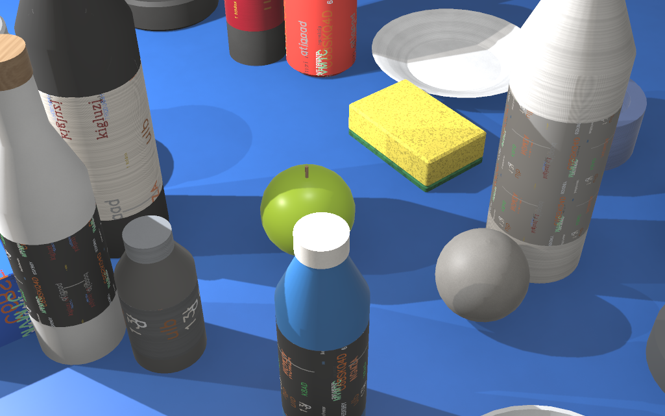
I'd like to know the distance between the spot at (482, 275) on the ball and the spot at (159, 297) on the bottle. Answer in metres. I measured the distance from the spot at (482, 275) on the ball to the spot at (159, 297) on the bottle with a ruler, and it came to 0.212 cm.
That 0.212 cm doesn't fit this picture. I'd estimate 0.212 metres.
